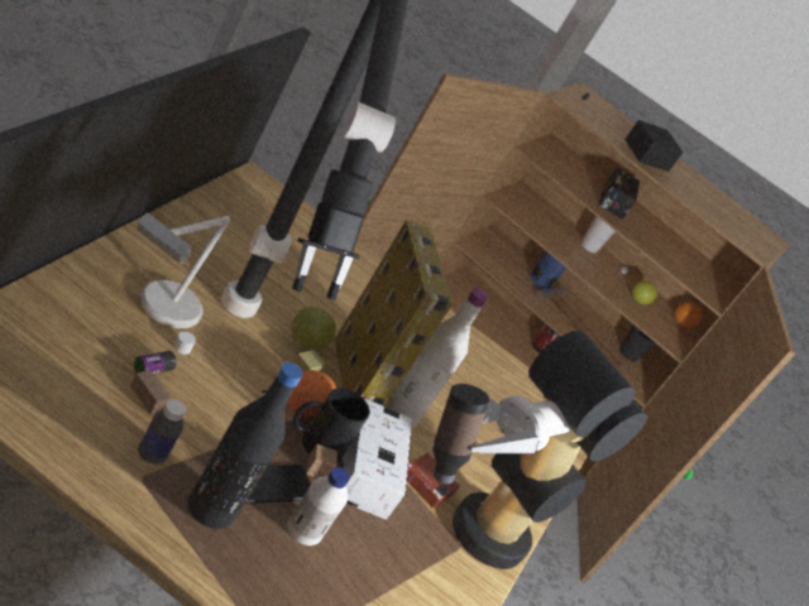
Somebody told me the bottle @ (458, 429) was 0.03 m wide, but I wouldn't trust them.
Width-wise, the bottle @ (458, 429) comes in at 0.05 m.
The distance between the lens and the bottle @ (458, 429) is 1.51 m.
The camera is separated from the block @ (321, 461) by 1.84 m.
